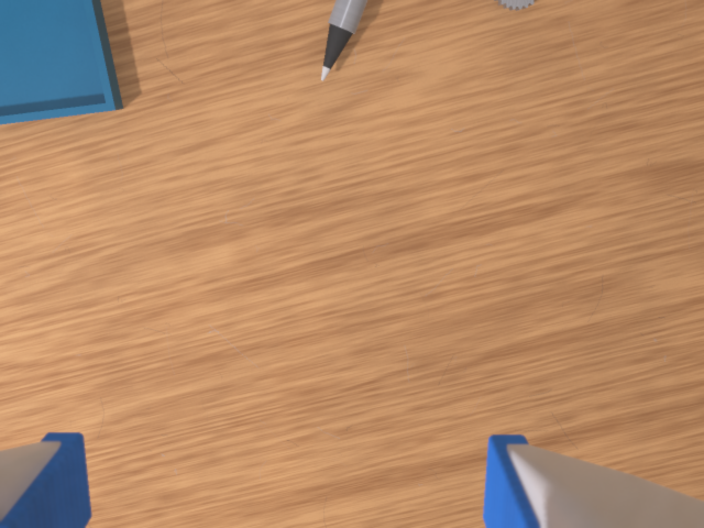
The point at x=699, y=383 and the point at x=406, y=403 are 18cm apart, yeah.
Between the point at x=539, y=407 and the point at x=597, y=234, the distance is 11.4cm.
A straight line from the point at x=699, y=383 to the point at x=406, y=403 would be 18cm long.
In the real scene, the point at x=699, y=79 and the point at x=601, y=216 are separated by 8.7cm, point to point.
